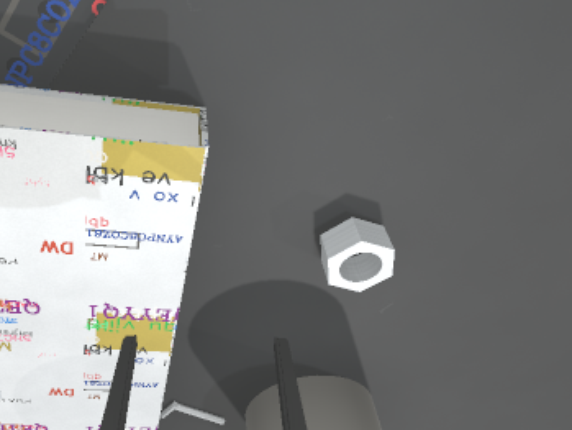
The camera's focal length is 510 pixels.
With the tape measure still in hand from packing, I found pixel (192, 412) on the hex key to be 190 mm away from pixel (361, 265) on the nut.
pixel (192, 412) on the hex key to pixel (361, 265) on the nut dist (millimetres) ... 190
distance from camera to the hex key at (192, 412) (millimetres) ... 397
